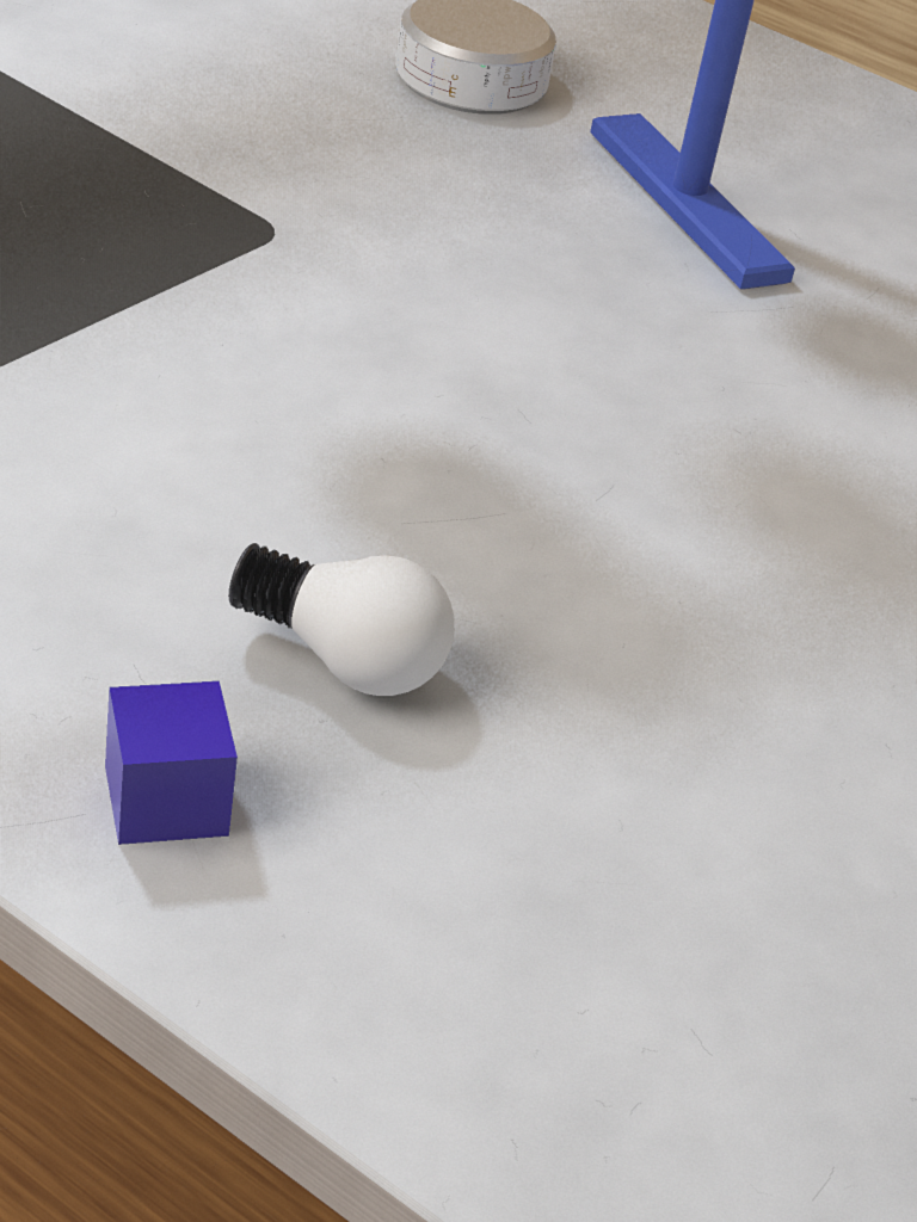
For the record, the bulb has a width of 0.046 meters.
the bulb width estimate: 0.046 meters
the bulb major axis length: 0.085 meters
